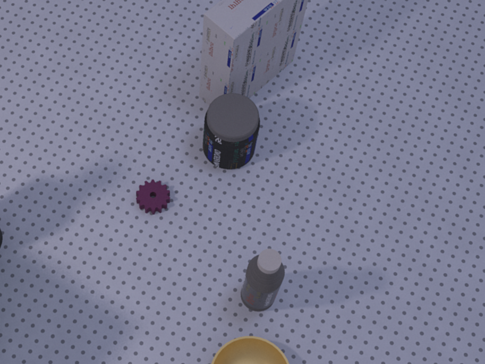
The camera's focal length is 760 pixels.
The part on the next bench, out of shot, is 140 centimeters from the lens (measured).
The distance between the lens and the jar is 110.1 centimeters.
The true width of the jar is 8 centimeters.
